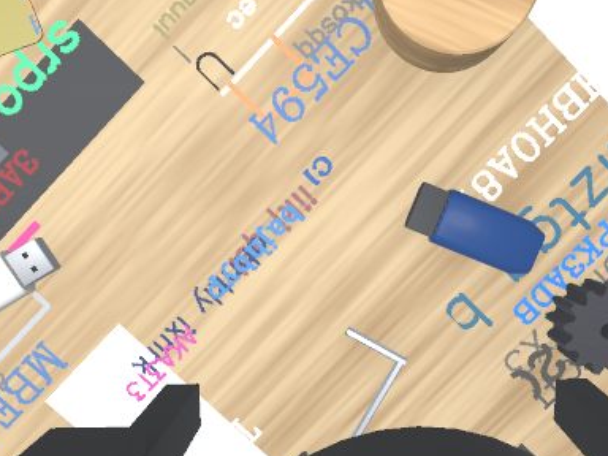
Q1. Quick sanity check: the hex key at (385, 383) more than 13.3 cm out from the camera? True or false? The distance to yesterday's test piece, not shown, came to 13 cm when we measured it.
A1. true

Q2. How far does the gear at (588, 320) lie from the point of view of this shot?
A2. about 14.8 cm

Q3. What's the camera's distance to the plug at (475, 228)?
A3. about 15.4 cm

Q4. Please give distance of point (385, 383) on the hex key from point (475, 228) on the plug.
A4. about 6.3 cm

